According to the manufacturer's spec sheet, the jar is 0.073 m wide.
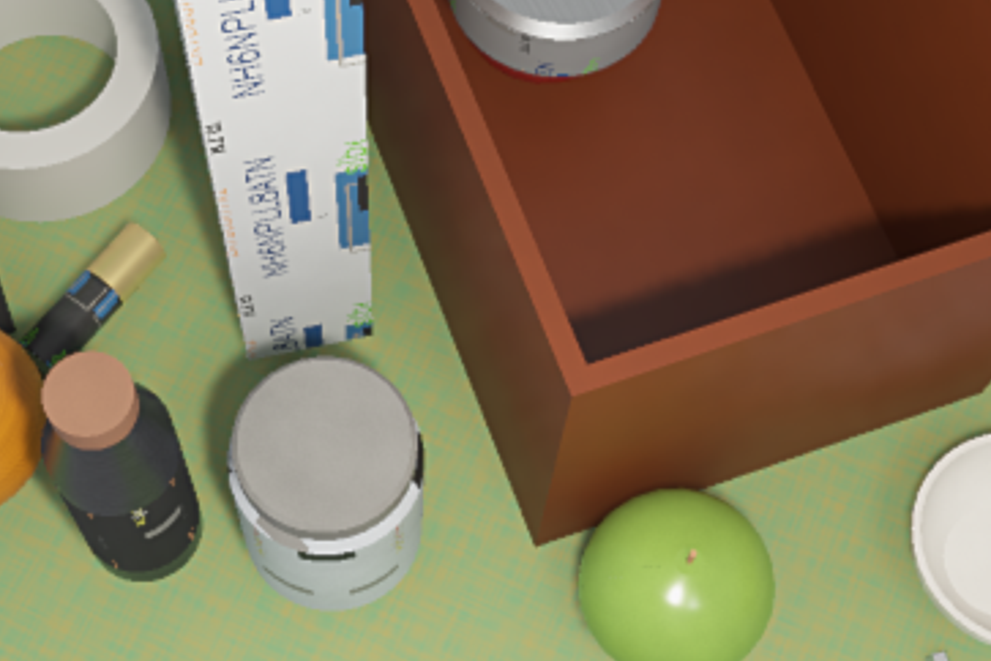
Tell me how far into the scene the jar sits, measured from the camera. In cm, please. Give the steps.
Real span: about 7.3 cm, as given
Edge pixels: (230, 484), (421, 484)
Span in pixels = 421 - 230 = 191 px
Focal length: about 1860 px
Depth = focal length * real span / span in pixels = 1860 * 7.3 / 191 = 71.1 cm
